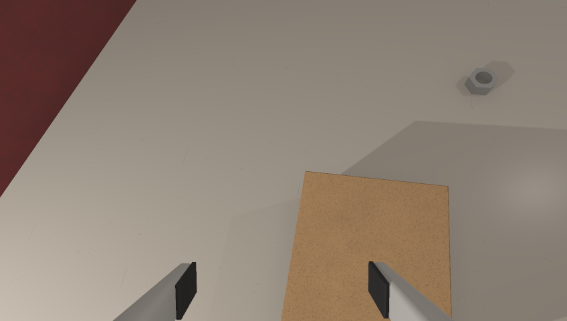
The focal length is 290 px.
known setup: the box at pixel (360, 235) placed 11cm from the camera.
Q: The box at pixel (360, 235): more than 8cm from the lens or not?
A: Yep
